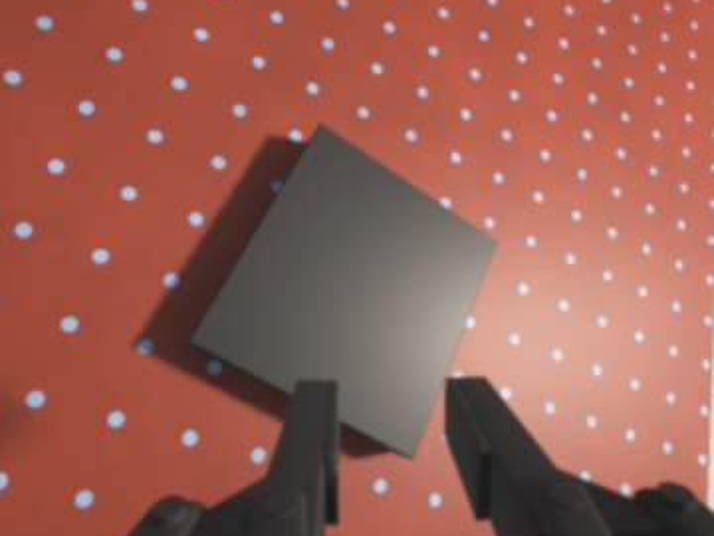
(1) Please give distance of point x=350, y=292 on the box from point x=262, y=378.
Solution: I'd say 5.1 cm.
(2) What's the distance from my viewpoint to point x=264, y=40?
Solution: Looks like 24.5 cm.
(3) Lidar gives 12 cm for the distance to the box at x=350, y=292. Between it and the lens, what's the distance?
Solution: The answer is 12 cm.
